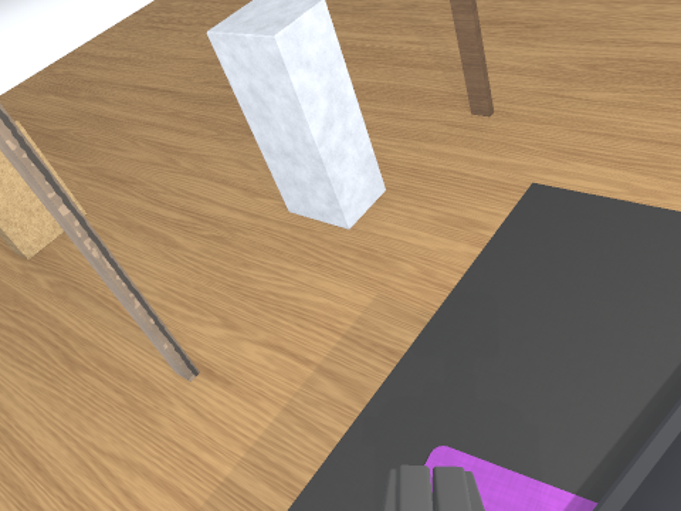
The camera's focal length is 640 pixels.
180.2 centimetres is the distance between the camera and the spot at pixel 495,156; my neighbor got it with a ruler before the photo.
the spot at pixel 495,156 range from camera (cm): 180.2
